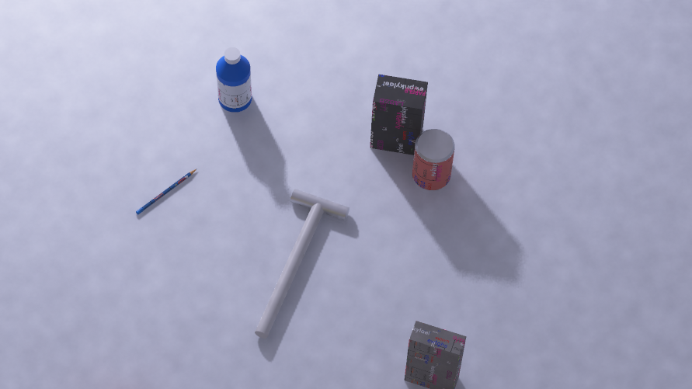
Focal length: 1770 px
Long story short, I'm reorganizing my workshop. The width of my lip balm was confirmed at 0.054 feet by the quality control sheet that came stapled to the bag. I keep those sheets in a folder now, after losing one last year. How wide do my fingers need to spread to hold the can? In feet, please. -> around 0.2 feet
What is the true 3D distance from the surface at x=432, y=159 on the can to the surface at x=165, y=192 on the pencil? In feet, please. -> around 1.7 feet
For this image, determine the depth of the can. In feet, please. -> around 10.8 feet
